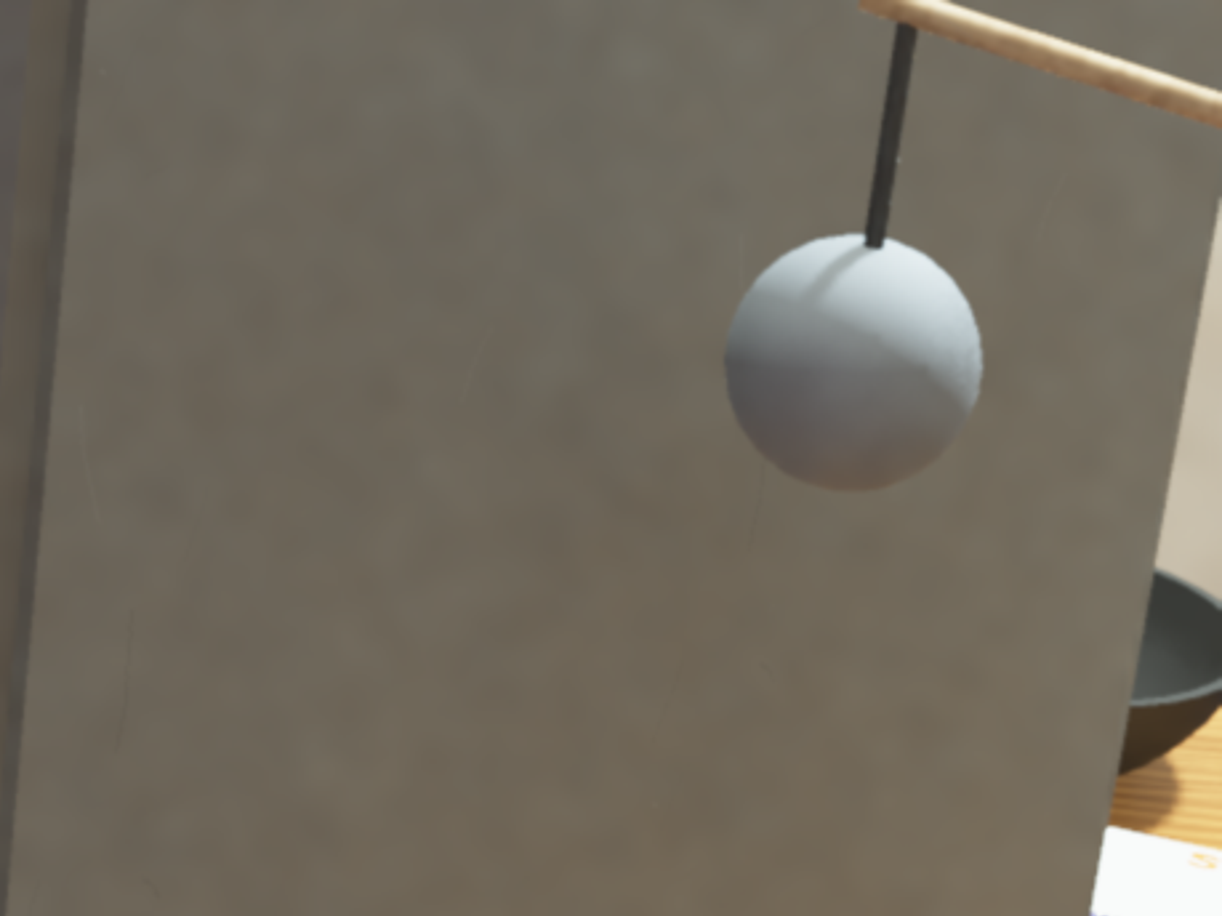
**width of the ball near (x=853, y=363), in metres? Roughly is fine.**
0.04 m

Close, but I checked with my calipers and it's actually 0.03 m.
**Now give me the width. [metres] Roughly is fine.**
0.03 m

